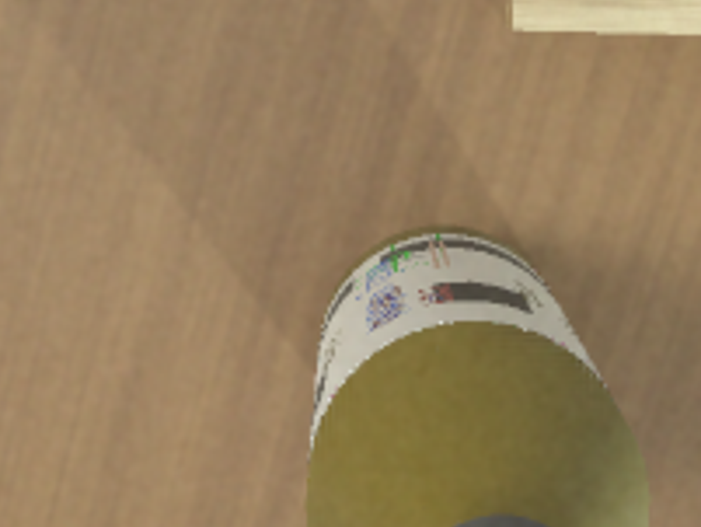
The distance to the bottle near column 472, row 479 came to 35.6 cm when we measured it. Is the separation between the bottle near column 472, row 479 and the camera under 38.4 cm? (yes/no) yes
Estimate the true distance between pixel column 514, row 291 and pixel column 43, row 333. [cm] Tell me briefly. It comes to 18.7 cm.
